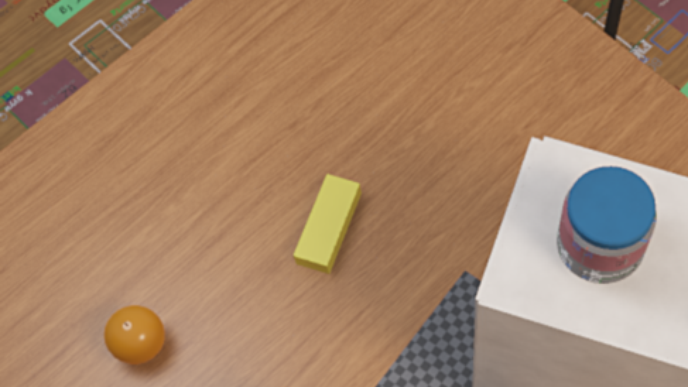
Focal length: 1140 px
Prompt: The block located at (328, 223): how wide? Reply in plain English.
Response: 0.051 m, roughly.

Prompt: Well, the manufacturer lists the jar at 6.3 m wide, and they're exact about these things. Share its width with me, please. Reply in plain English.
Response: I think there's been a mix-up: it looks like 0.087 m, not 6.3 m.

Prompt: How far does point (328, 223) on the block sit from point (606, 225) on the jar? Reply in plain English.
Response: Estimated: 0.547 m.

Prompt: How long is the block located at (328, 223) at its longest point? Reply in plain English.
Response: close to 0.132 m

